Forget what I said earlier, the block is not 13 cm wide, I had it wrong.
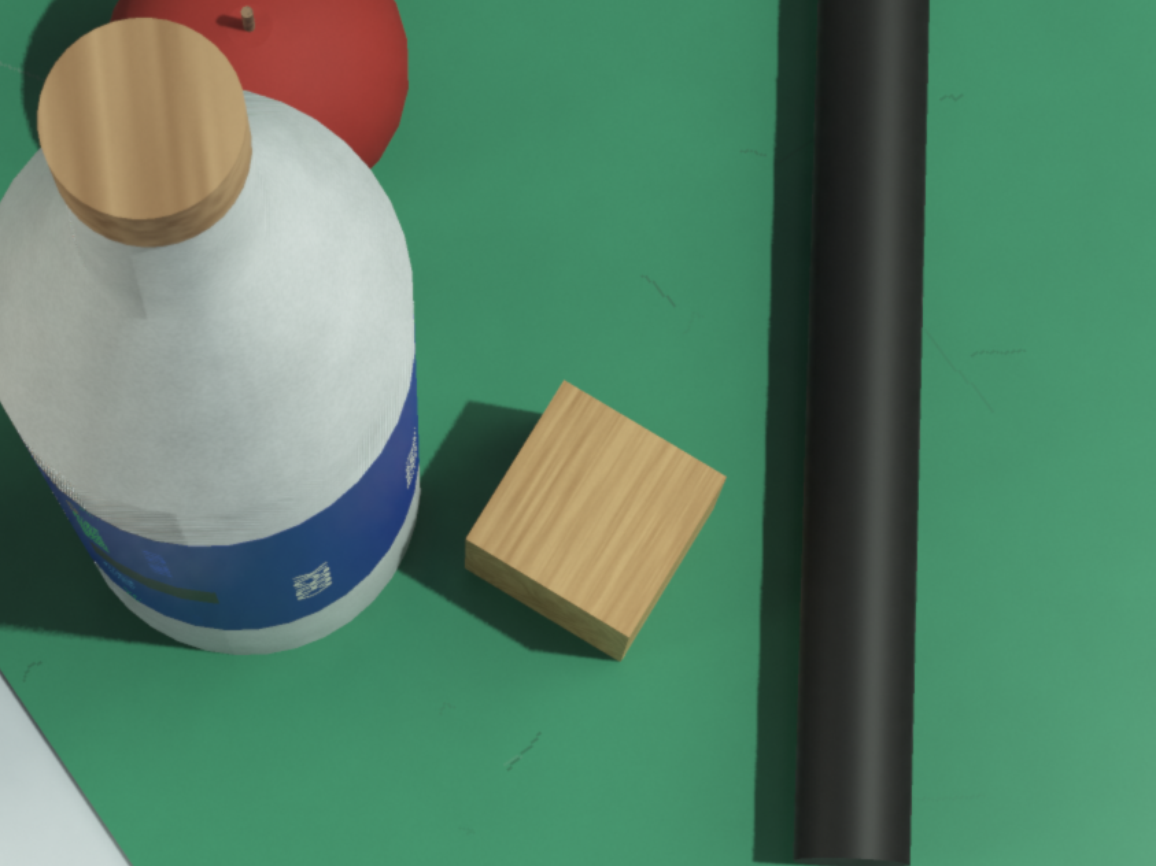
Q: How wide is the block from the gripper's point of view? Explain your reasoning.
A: Depth ≈ 79.8 cm
Edge pixels: (509, 470), (675, 570)
Span in the image = √((675 − 509)² + (570 − 470)²) = 194 px
Focal length ≈ 3810 px
Real span = depth × span in the image ÷ focal length = 79.8 × 194 ÷ 3810 = 4.1 cm
